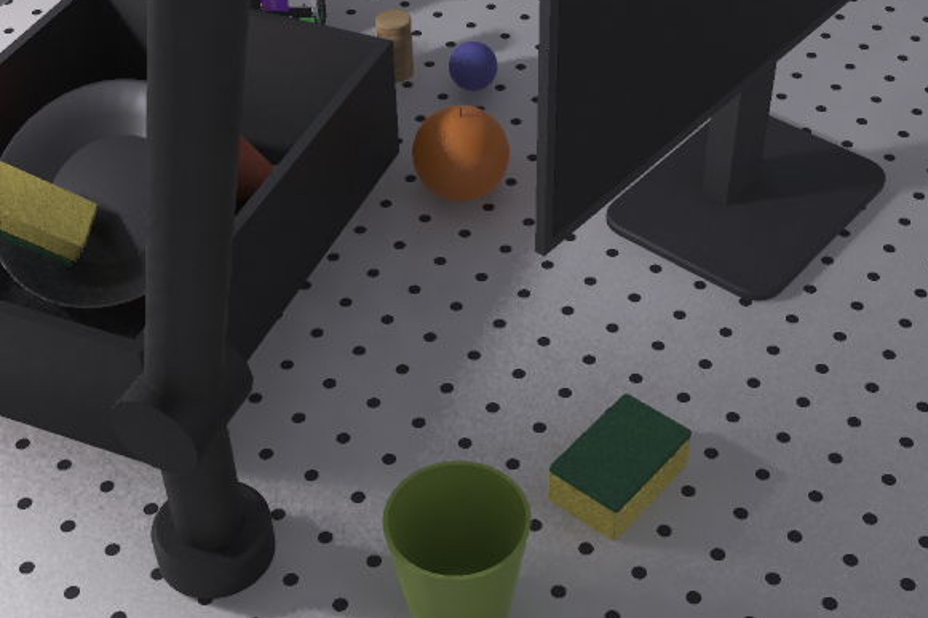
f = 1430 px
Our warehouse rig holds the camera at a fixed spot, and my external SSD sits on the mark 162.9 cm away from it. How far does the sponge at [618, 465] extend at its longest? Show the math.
Distance from the camera ~ 100.3 cm
Edges: (572, 514), (665, 415)
Span in the image = sqrt((665 - 572)**2 + (514 - 415)**2) = 136 px
Real span = distance from the camera * span in the image / focal length = 100.3 * 136 / 1430 = 9.5 cm
